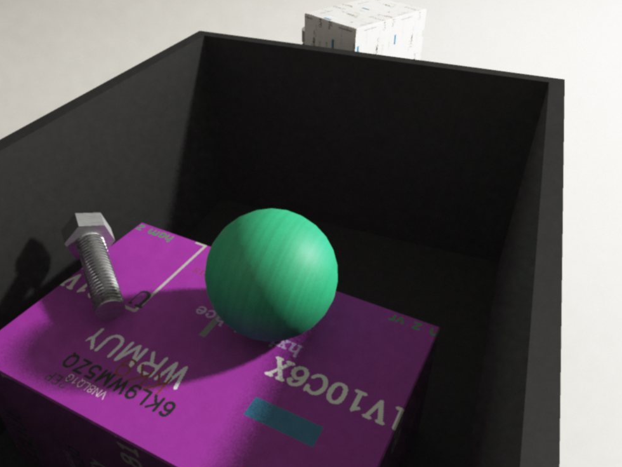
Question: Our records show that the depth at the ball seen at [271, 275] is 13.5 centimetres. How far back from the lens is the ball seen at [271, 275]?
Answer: 13.5 centimetres

